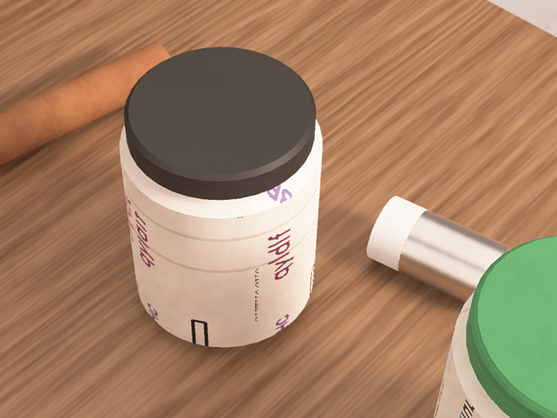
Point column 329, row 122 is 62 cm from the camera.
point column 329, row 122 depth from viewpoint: 62 cm
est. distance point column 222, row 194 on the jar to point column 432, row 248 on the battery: 13 cm
